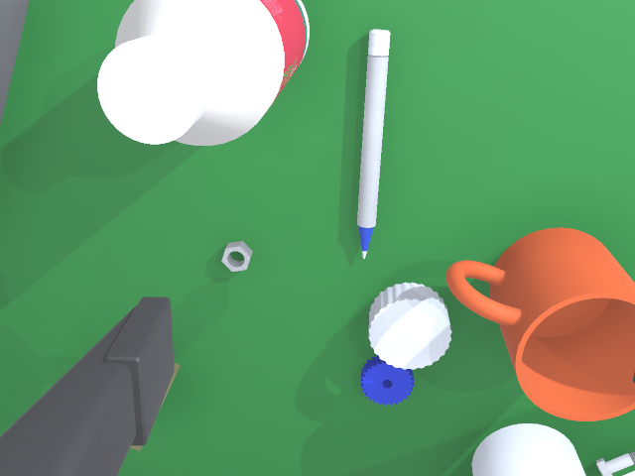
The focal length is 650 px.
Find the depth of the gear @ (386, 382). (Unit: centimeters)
42.8 cm

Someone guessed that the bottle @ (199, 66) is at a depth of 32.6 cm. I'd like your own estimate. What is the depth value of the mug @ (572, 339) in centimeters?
39.7 cm

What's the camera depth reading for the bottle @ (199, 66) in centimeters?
19 cm

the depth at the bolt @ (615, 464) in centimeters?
43.3 cm

